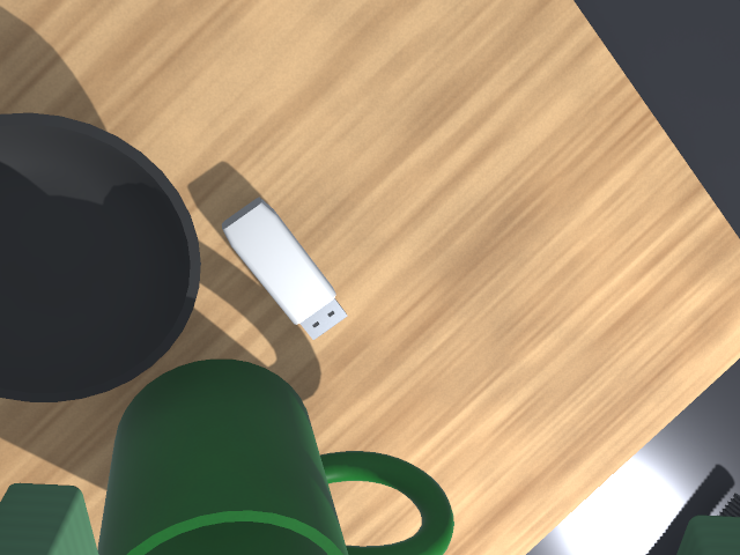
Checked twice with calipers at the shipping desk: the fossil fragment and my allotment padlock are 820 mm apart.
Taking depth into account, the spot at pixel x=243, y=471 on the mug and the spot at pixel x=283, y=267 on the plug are 70 mm apart.
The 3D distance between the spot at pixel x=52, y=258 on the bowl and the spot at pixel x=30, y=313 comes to 19 mm.
